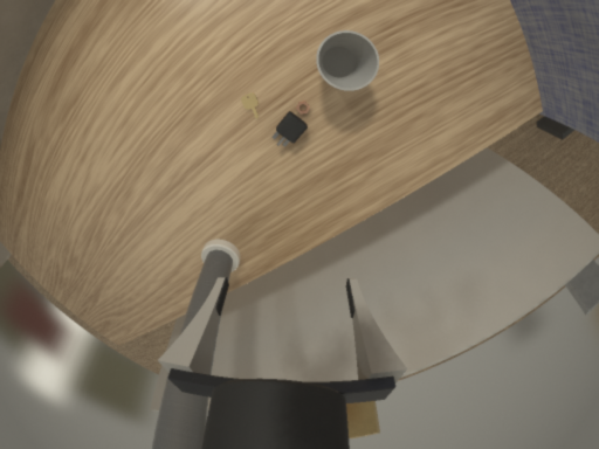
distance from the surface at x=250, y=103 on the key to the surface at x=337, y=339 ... 0.618 meters
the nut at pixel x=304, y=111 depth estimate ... 0.377 meters
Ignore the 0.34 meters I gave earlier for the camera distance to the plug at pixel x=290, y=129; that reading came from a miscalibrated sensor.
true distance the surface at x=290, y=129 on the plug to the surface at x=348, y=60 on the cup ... 0.147 meters
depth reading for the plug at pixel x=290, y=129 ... 0.372 meters
